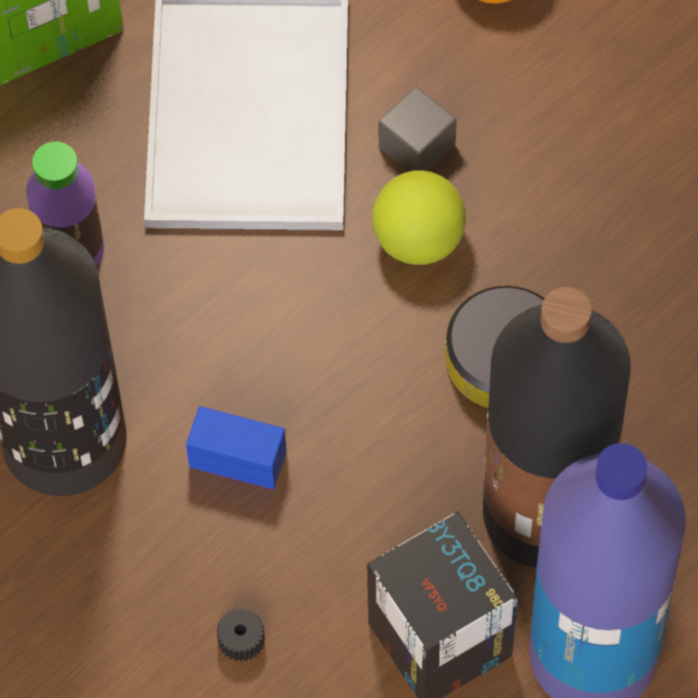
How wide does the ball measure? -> 0.07 metres
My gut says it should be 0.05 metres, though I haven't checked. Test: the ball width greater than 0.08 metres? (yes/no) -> no
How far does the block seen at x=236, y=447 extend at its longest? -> 0.07 metres
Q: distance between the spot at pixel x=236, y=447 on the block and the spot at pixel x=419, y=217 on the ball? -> 0.21 metres
